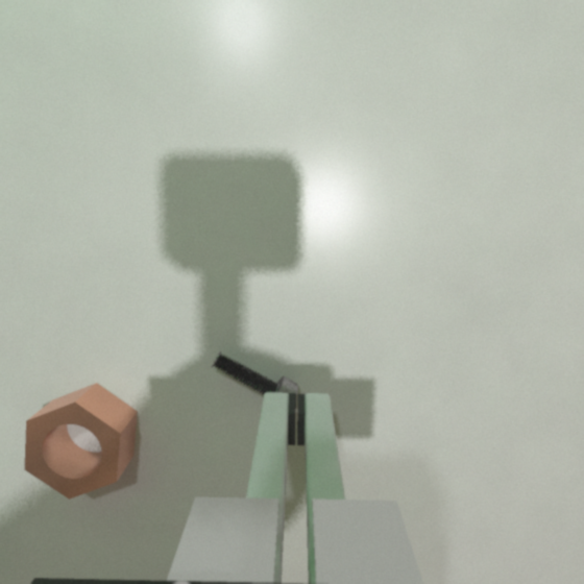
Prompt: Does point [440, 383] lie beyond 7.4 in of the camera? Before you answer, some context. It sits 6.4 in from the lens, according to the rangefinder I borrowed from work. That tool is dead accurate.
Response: no

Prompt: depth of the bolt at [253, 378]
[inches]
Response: about 6 in

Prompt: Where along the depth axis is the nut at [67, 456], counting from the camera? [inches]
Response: about 6.3 in

